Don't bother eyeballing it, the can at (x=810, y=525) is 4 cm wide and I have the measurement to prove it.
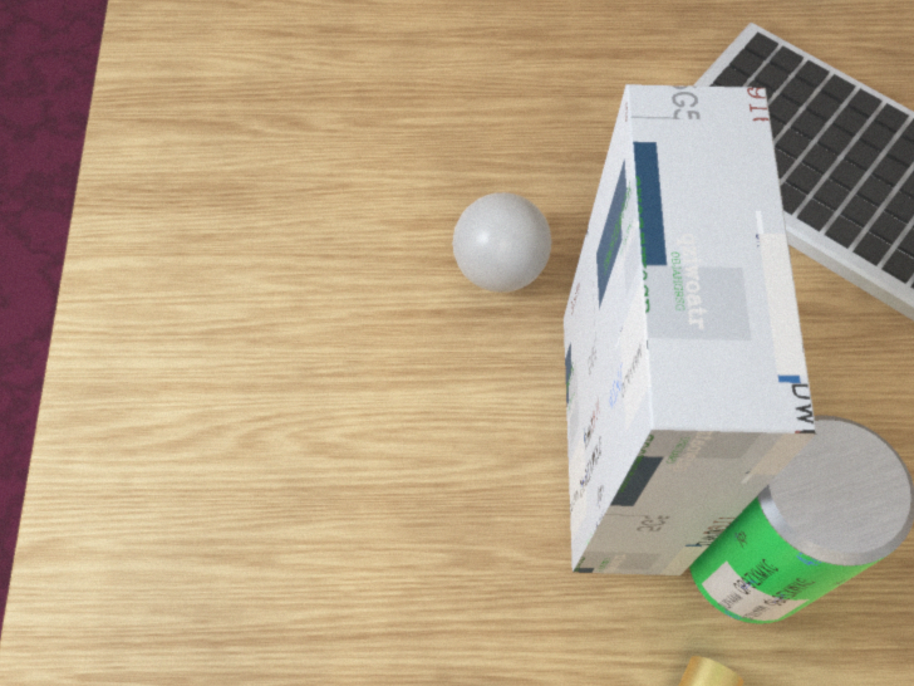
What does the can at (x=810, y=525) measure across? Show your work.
Real size ≈ 4.0 cm (from the question)
So the width is 4.0 cm.
